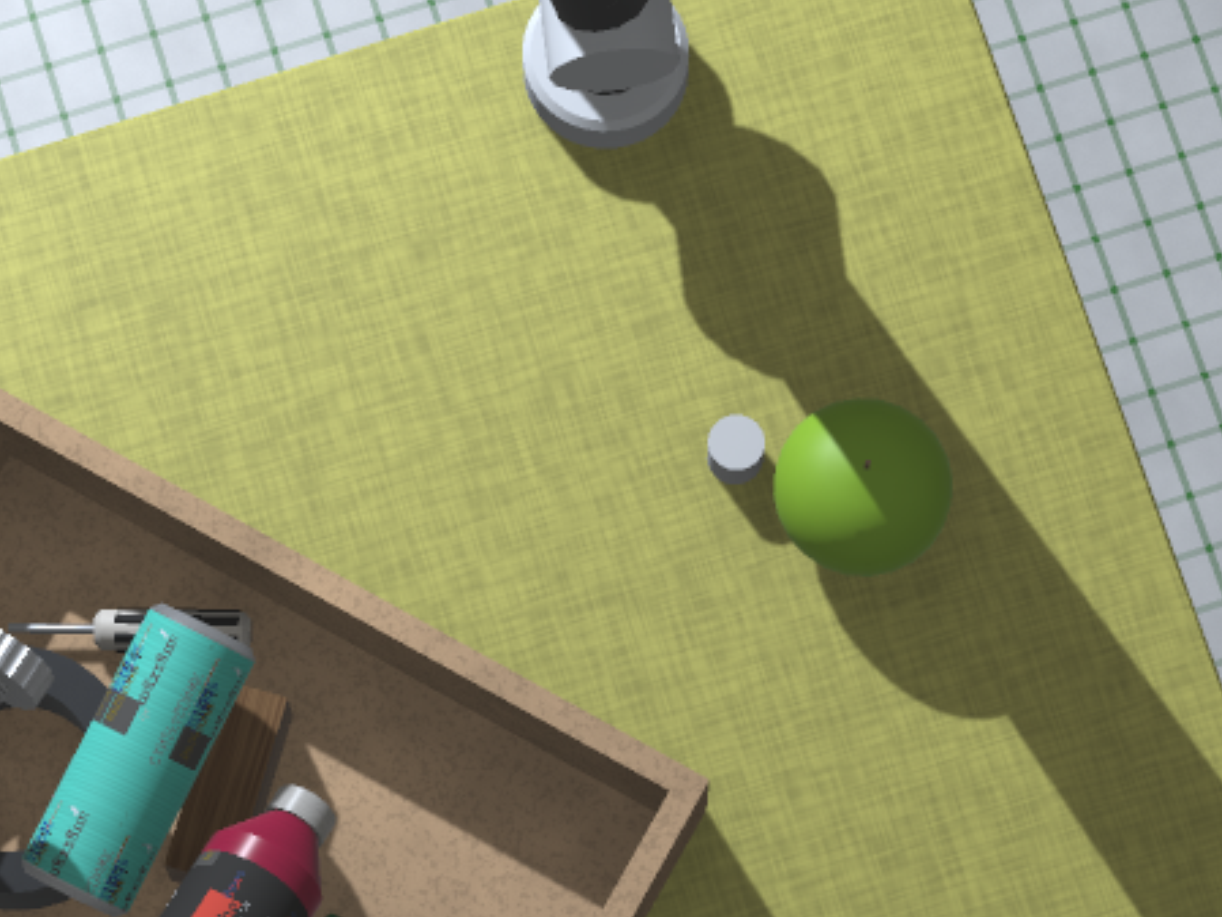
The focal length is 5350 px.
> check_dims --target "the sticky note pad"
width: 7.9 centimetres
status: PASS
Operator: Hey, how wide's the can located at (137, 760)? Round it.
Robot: 5 centimetres
